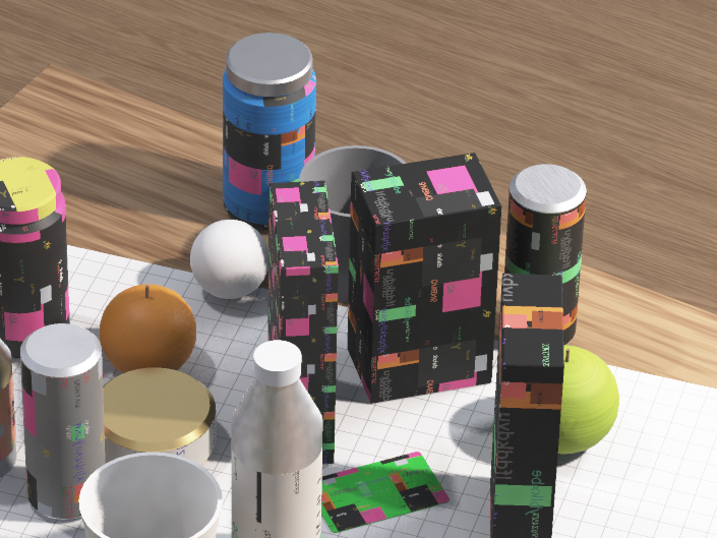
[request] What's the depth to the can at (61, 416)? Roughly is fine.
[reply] 237 centimeters
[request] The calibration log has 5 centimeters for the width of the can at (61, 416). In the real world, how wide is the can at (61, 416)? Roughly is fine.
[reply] 5 centimeters
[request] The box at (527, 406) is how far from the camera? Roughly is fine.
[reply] 222 centimeters
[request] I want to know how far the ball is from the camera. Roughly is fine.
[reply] 248 centimeters
